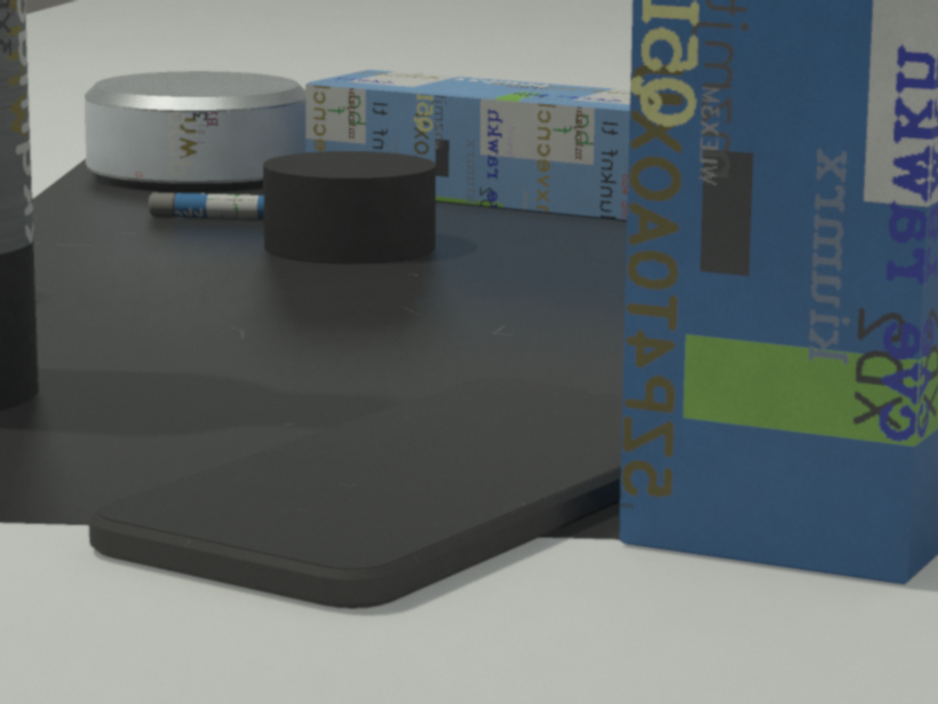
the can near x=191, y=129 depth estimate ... 1003 millimeters.
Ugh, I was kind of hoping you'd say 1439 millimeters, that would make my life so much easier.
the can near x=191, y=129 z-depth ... 1003 millimeters.
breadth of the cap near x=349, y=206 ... 56 millimeters.
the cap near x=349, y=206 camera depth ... 879 millimeters.
